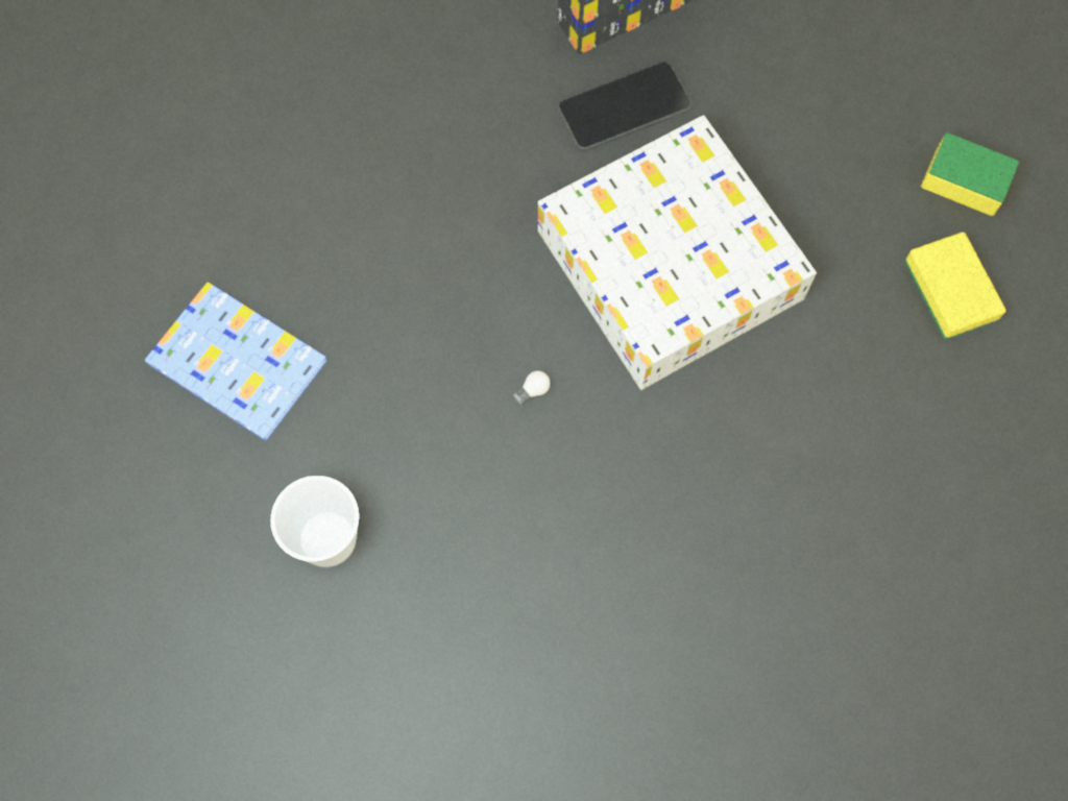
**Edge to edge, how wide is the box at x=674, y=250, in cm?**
~24 cm

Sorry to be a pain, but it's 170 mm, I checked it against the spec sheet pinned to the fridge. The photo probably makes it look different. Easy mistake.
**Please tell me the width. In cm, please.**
17 cm

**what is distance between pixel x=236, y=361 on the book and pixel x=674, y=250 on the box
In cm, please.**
~37 cm

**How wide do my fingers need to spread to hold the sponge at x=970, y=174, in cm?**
~7 cm

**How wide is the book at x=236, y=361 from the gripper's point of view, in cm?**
~8 cm

